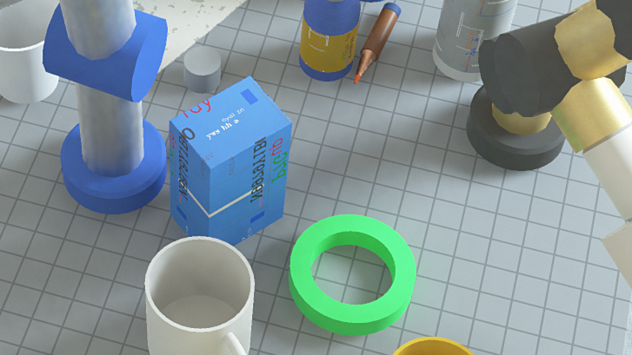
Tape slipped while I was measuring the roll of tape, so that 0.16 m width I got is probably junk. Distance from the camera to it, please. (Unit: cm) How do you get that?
True size: about 11.0 cm
Edges: (291, 259), (412, 290)
Size in pixels = sqrt((412 - 291)^2 + (290 - 259)^2) = 125 px
Focal length: about 1460 px
Distance from the camera = focal length * true size / size in pixels = 1460 * 11.0 / 125 = 128.5 cm
